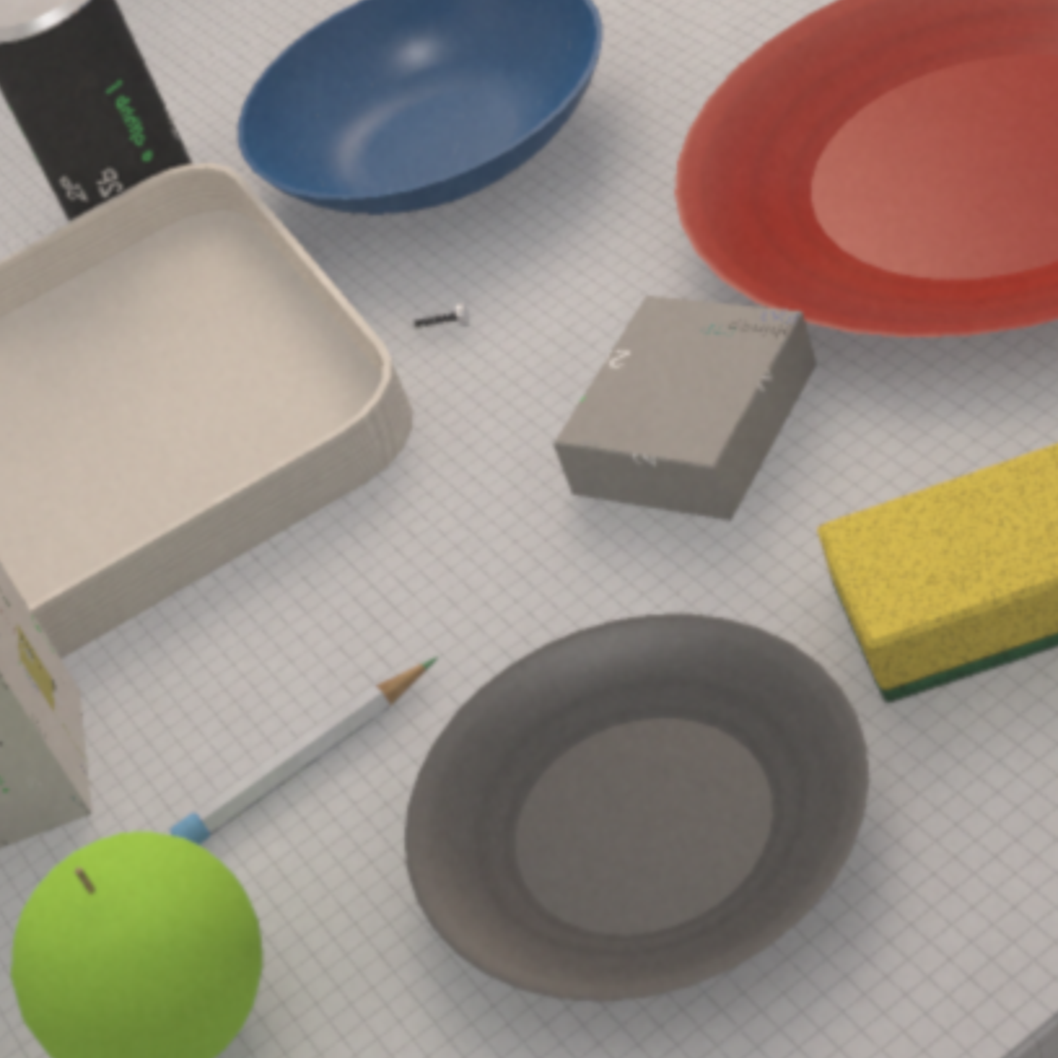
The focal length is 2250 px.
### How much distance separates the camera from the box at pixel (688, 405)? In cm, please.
Measured from the camera, the box at pixel (688, 405) is 81.2 cm away.

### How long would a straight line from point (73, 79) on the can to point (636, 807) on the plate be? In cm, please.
Between point (73, 79) on the can and point (636, 807) on the plate, the distance is 45.6 cm.

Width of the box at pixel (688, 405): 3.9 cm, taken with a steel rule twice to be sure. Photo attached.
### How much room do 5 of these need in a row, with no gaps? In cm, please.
It works out to 19.5 cm.

